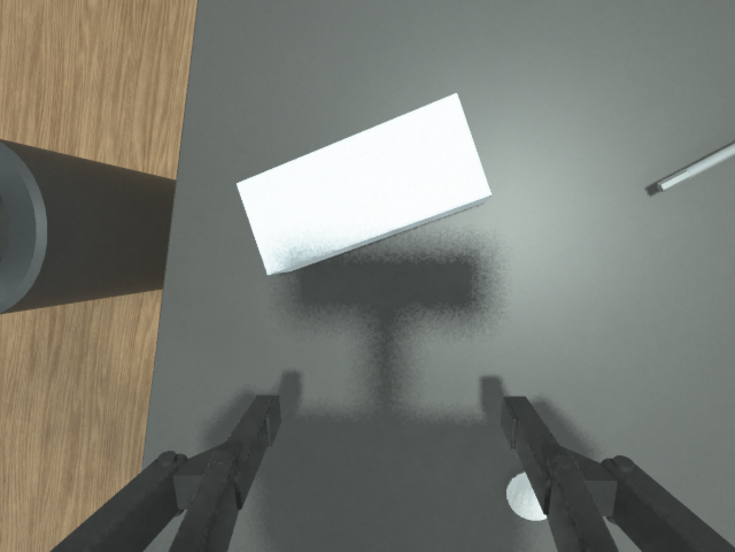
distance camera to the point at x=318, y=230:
17.5 centimetres
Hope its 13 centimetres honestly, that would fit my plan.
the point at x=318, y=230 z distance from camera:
17.5 centimetres
